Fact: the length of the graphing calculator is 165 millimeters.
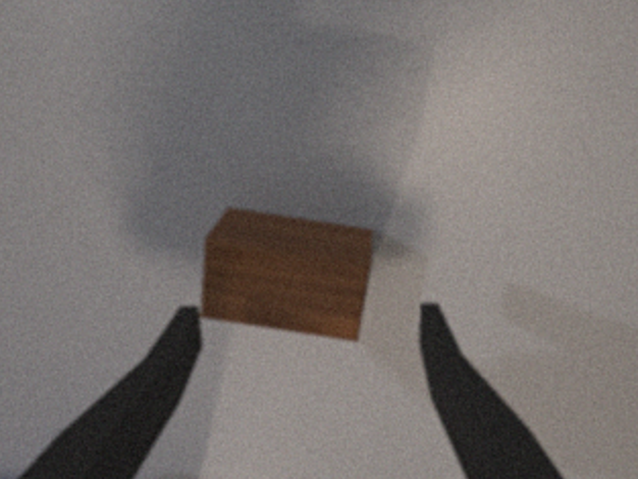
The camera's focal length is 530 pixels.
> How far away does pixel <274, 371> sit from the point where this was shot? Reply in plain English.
About 214 millimeters from the camera.
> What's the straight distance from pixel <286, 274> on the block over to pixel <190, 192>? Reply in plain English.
It comes to 50 millimeters.
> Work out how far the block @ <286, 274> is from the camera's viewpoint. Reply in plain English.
Maybe 163 millimeters.
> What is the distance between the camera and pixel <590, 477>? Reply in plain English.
Roughly 220 millimeters.
